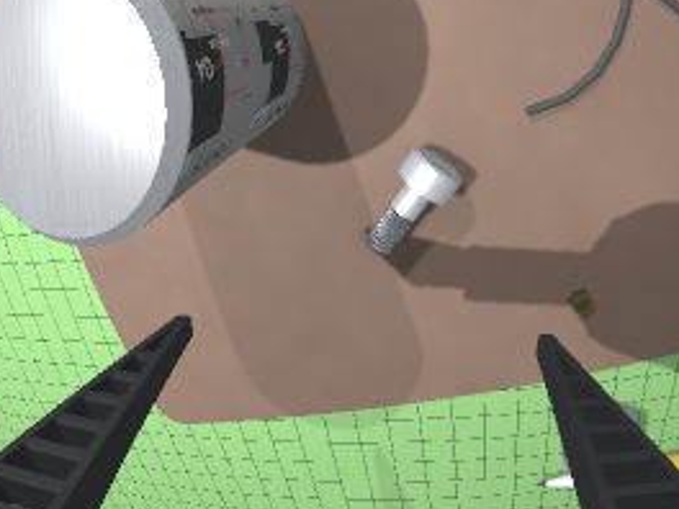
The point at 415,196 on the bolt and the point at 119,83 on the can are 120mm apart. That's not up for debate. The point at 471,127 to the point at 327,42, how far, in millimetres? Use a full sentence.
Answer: The 3D distance between the point at 471,127 and the point at 327,42 comes to 64mm.
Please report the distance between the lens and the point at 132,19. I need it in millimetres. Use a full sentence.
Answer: In camera coordinates, the point at 132,19 has a depth of 95mm.
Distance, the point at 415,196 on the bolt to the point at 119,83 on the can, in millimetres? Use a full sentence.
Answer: The distance from the point at 415,196 on the bolt to the point at 119,83 on the can is 120mm.
